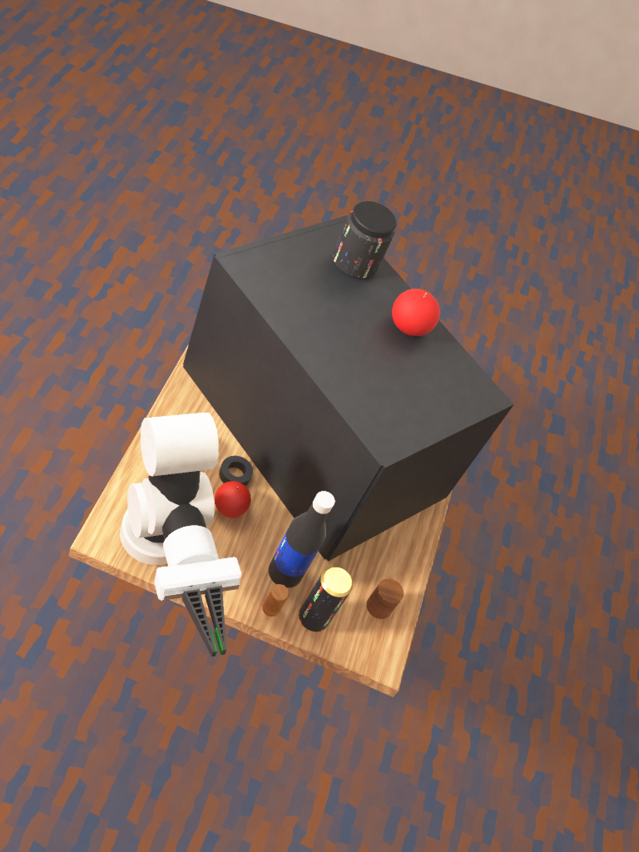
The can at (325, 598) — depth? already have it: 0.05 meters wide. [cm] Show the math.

Physical size = 5.0 cm (given)
Edges: (311, 590), (338, 608)
Apparent size = √((338 - 311)² + (608 - 590)²) = 32 px
Focal length ≈ 980 px
Distance = focal length · physical size / apparent size = 980 · 5.0 / 32 = 153.1 cm
